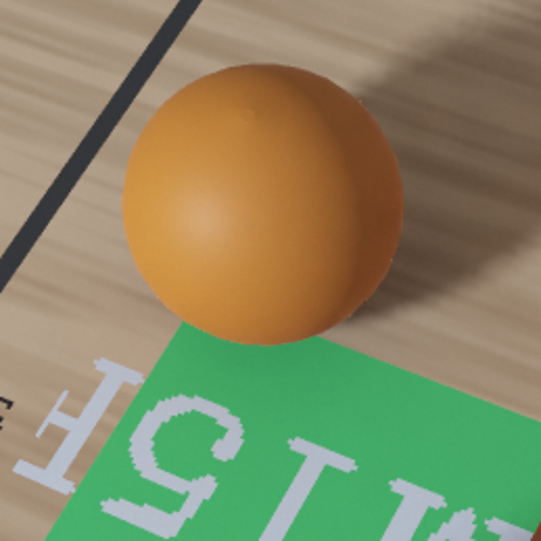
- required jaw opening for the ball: 4cm
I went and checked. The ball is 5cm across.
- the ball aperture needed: 5cm
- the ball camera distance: 42cm
